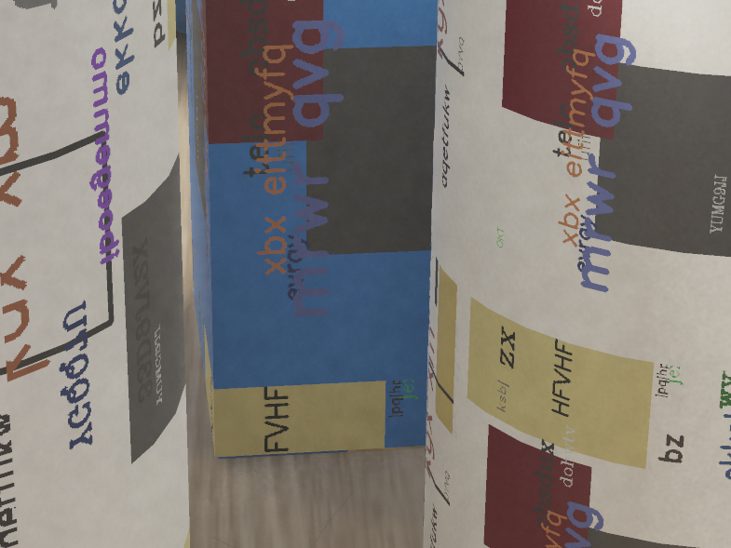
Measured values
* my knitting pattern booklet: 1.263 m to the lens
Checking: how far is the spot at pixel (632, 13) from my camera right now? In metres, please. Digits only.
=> 0.228
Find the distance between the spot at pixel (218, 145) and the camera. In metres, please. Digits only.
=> 0.307
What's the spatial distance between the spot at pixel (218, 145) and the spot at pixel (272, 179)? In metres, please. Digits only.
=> 0.01
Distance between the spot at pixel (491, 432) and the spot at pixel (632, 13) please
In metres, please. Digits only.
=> 0.061
